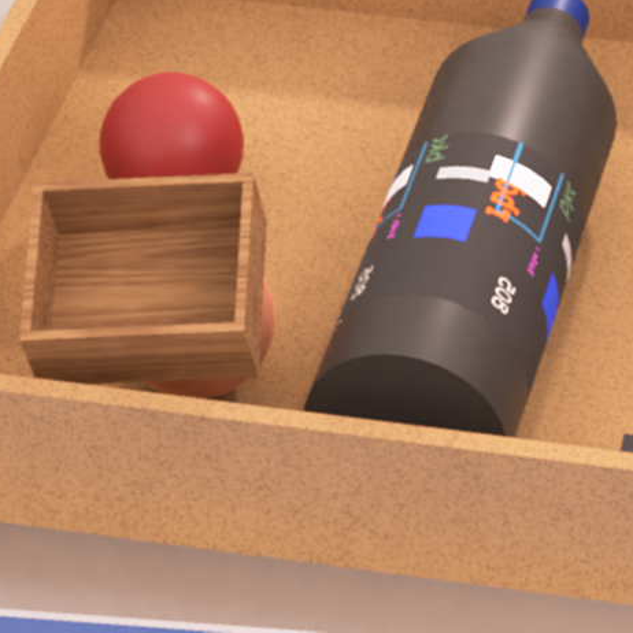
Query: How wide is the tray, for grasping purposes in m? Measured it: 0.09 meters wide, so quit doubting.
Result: For the tray, the width is 0.09 meters.
